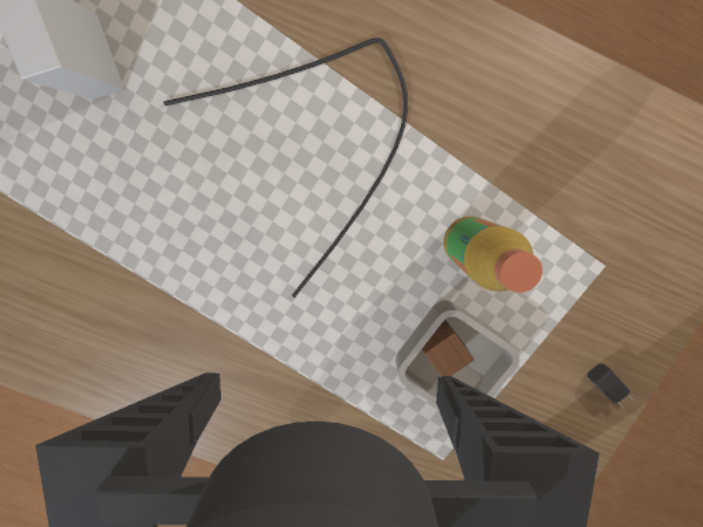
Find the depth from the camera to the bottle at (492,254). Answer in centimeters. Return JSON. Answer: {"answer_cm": 30.6}
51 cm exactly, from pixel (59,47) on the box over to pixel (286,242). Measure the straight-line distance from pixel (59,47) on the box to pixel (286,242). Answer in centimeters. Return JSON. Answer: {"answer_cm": 51}
